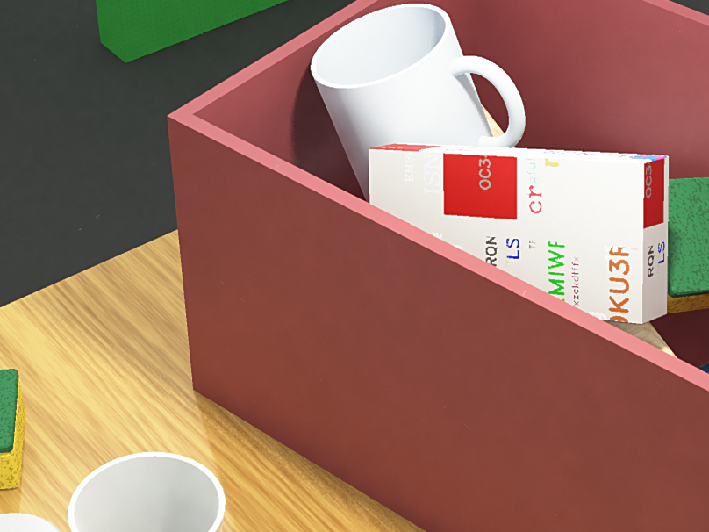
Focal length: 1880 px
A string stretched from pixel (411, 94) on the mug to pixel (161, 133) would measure 182.8 centimeters.
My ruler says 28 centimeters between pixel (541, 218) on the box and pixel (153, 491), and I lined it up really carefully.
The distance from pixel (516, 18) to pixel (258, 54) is 185.3 centimeters.
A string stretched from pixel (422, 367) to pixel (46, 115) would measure 201.8 centimeters.
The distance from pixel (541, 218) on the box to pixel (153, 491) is 28 centimeters.
